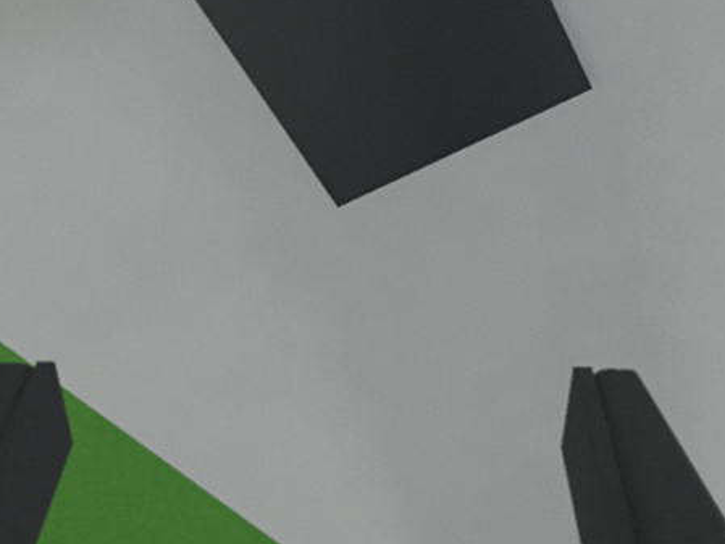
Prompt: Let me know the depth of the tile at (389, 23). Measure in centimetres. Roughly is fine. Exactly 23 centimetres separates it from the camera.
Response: 23 centimetres.

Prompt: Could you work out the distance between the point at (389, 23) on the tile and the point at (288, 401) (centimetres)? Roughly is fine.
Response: 13 centimetres.

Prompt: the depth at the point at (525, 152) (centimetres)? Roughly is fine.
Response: 25 centimetres.

